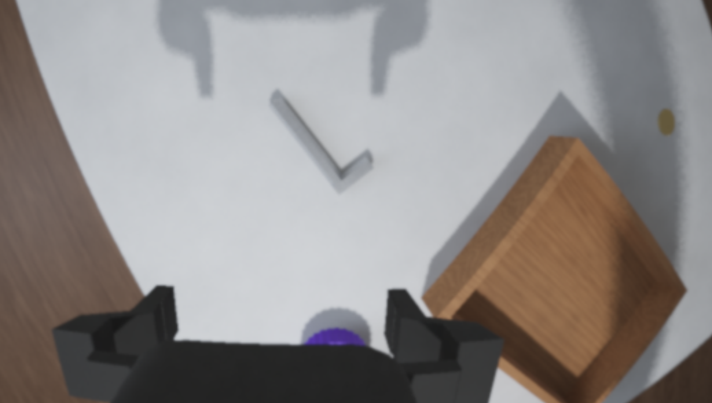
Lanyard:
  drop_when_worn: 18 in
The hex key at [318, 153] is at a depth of 9.8 in.
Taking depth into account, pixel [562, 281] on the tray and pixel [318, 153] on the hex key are 7.8 in apart.
